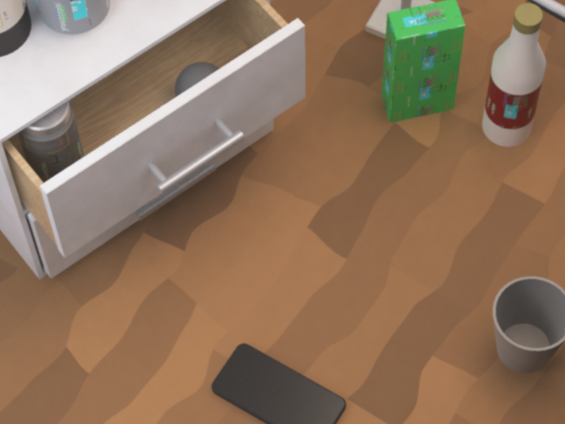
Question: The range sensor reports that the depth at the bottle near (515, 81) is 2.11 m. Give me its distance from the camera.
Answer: 2.11 m

